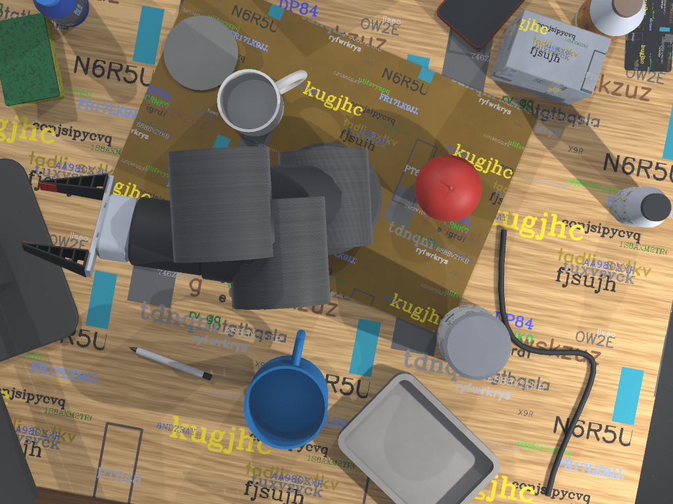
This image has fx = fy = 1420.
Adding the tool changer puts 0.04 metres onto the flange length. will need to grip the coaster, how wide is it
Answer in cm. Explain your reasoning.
Distance from the camera ~ 162.9 cm
Opposite edges: (174, 26), (226, 78)
Size in pixels = sqrt((226 - 174)**2 + (78 - 26)**2) = 74 px
Physical size = distance from the camera * size in pixels / focal length = 162.9 * 74 / 1420 = 8.5 cm
